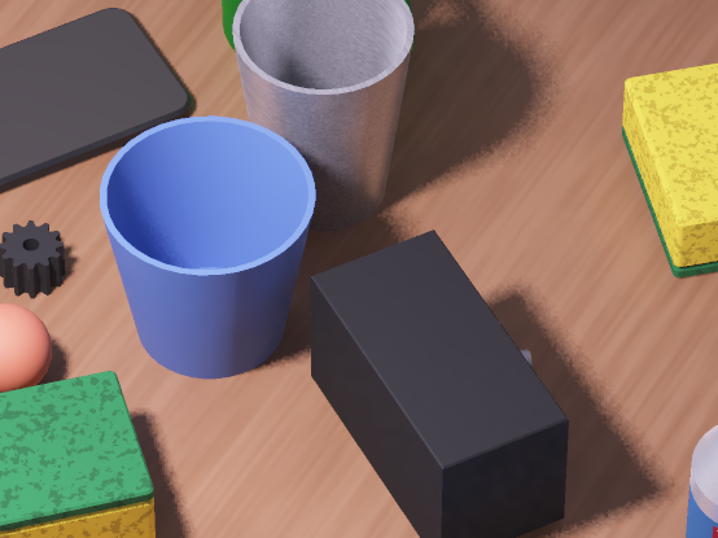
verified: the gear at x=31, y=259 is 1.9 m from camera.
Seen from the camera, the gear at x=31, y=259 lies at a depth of 1.9 m.
